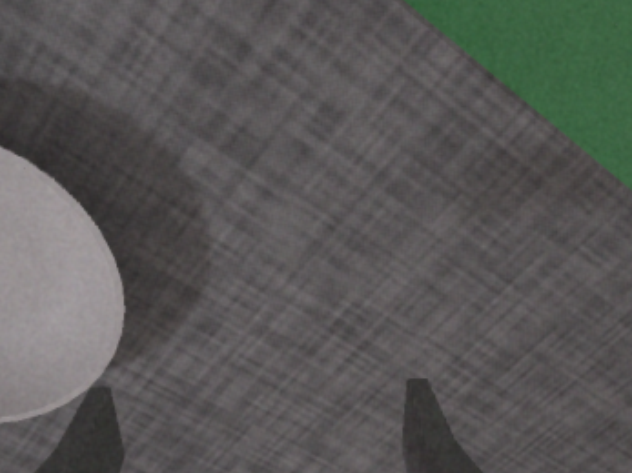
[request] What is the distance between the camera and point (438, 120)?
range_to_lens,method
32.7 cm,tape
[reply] 32.7 cm
